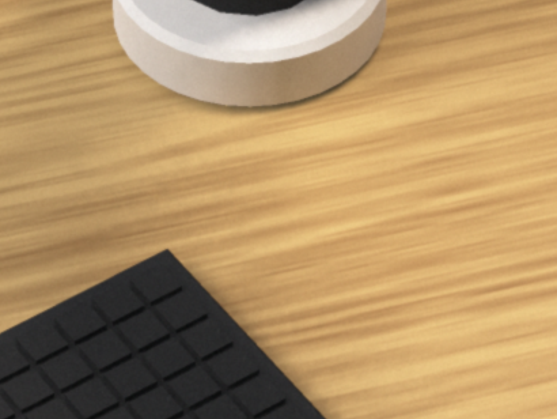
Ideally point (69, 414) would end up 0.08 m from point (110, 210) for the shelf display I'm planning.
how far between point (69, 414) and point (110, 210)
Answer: 0.13 m
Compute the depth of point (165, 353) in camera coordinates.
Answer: 1.32 m
